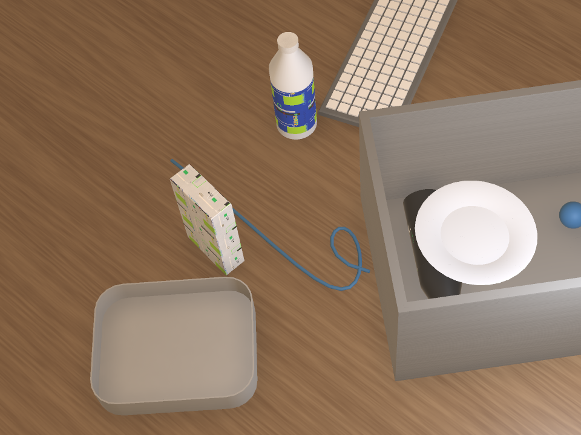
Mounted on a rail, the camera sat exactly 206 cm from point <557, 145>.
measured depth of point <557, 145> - 206 cm
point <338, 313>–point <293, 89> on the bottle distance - 47 cm
